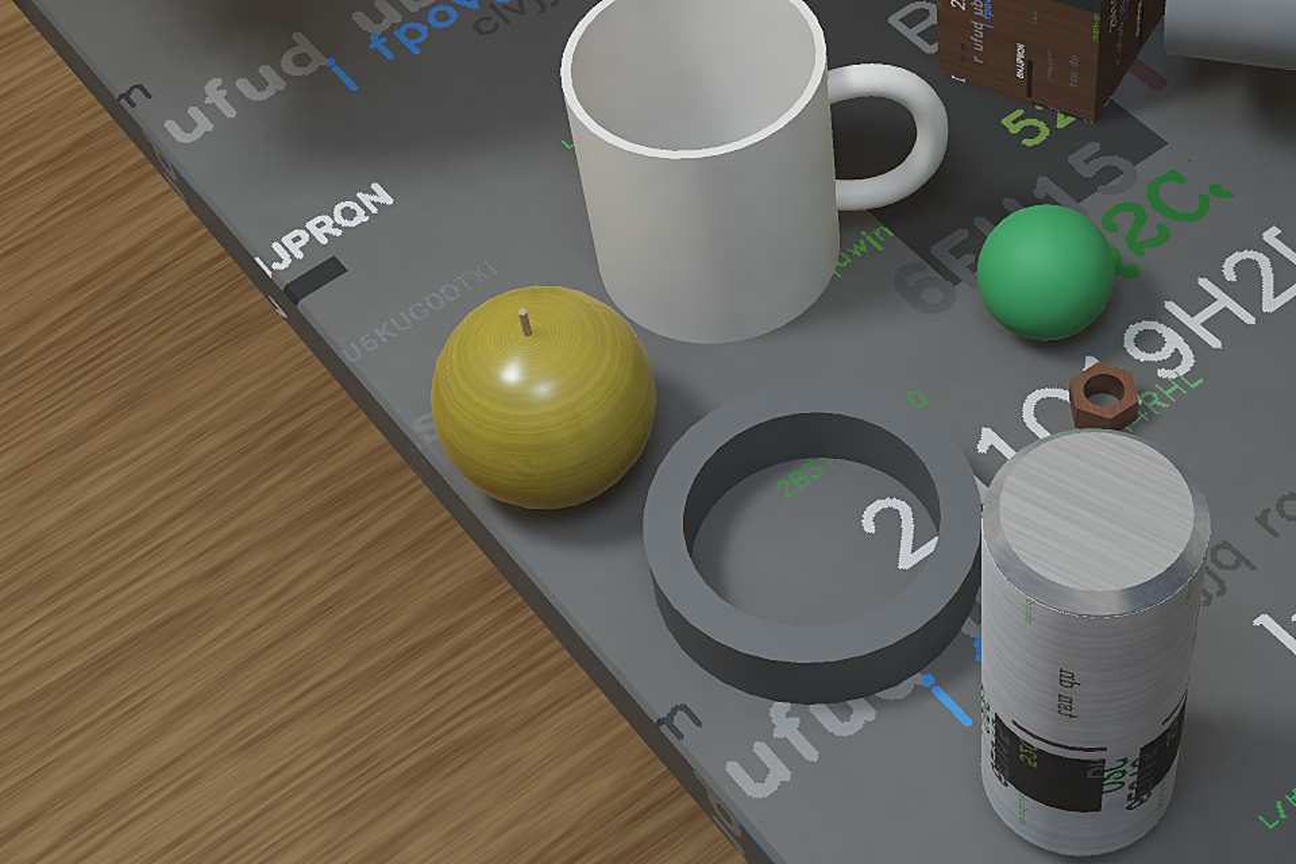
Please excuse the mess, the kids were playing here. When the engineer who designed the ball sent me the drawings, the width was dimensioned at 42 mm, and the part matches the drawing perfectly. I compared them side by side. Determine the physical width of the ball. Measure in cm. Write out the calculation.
Real size ≈ 4.2 cm, as given
So the width is 4.2 cm.
